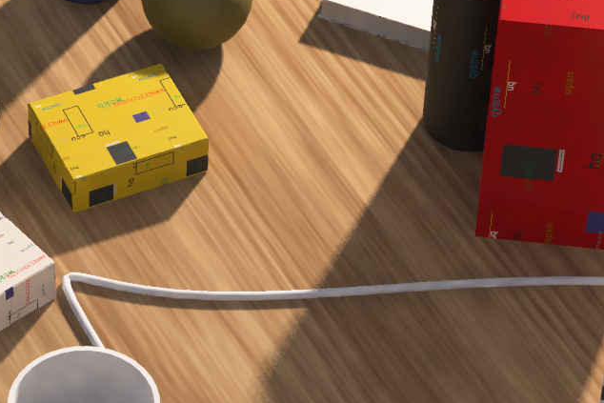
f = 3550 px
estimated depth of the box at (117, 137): 6.7 ft.
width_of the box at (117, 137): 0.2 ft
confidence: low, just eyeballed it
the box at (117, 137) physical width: 0.3 ft.
